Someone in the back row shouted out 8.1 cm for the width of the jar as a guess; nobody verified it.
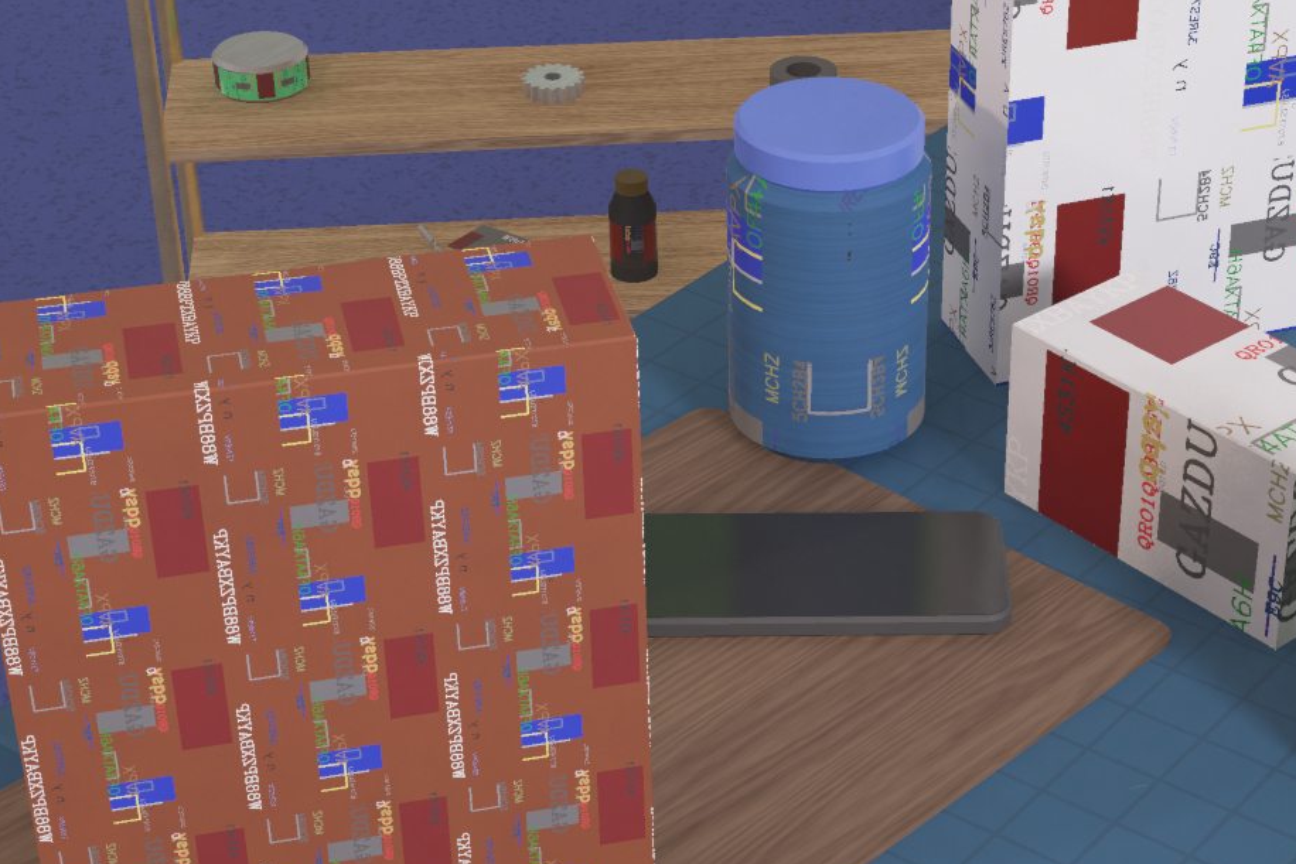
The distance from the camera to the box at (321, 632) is 78.1 cm.
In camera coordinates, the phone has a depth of 103.4 cm.
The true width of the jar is 7.3 cm.
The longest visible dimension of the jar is 14.2 cm.
